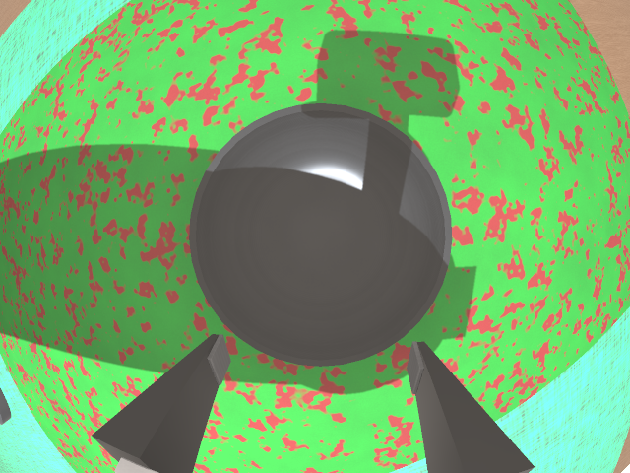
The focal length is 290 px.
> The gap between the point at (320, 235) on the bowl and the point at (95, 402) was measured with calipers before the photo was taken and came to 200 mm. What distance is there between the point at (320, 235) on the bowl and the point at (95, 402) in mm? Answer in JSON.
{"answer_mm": 200}
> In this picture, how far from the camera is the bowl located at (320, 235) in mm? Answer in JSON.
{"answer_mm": 119}
